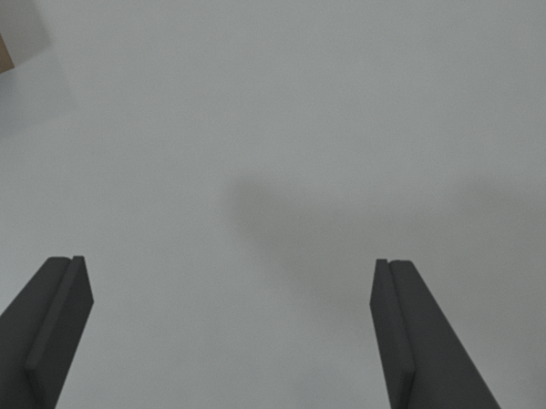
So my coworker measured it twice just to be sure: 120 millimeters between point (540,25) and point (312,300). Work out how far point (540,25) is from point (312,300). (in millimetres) 120 mm
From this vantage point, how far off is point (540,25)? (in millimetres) 190 mm
